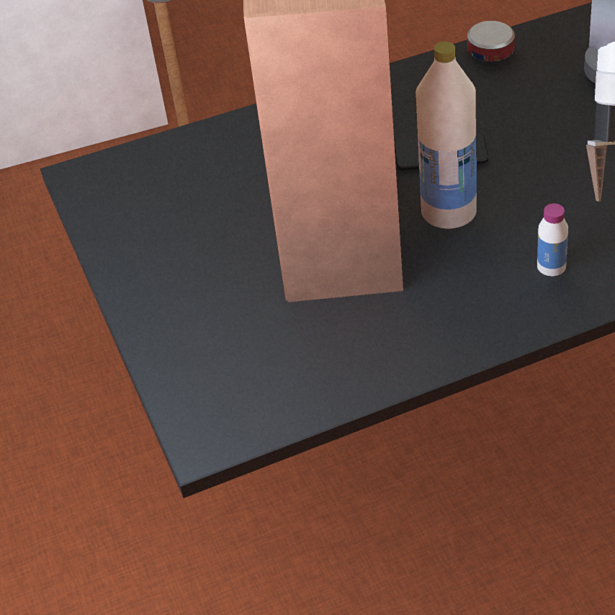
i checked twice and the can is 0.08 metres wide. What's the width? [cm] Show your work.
Physical size ≈ 8.0 cm (your figure)
So the width is 8.0 cm.
